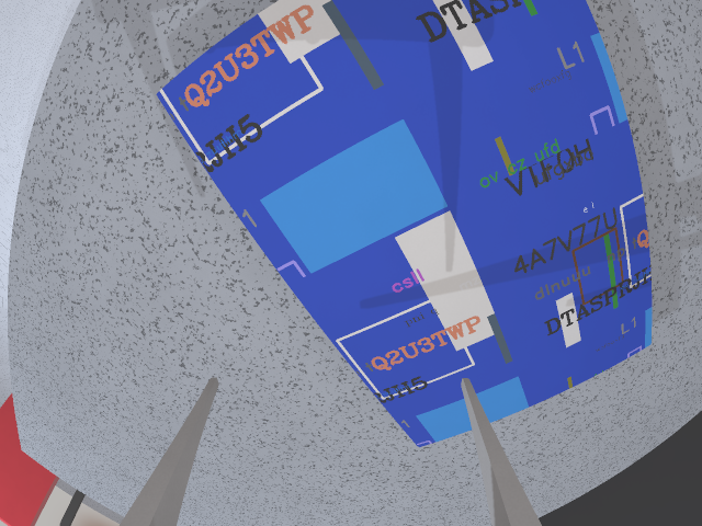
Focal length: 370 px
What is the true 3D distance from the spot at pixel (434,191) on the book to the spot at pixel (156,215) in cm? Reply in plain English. Taking depth into account, the spot at pixel (434,191) on the book and the spot at pixel (156,215) are 14.1 centimetres apart.
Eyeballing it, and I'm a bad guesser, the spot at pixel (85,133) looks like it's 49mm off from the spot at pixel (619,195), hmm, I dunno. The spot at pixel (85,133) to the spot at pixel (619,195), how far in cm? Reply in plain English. Measured point to point, the spot at pixel (85,133) and the spot at pixel (619,195) are 27 centimetres apart.
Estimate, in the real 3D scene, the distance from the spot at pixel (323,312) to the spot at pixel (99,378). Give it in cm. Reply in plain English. Measured point to point, the spot at pixel (323,312) and the spot at pixel (99,378) are 22.7 centimetres apart.
